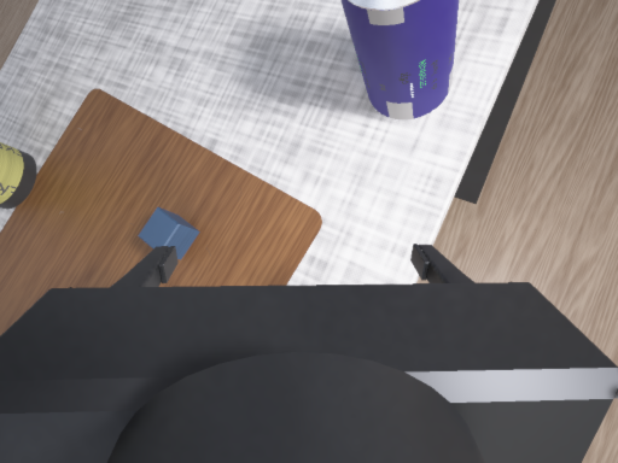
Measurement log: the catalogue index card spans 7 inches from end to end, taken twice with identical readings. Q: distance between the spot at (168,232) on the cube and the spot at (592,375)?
11.5 inches
